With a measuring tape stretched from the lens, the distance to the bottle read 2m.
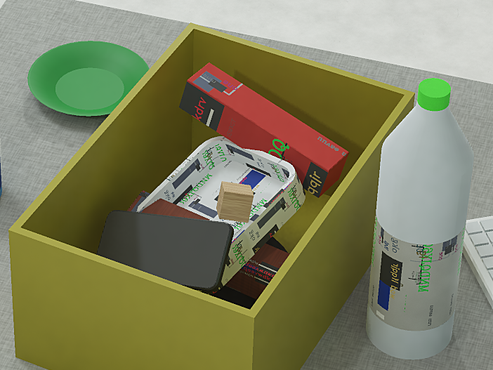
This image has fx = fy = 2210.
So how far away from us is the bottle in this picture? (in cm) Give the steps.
Depth: about 200.0 cm (your figure)
There's nothing to calculate: the depth is 200.0 cm.
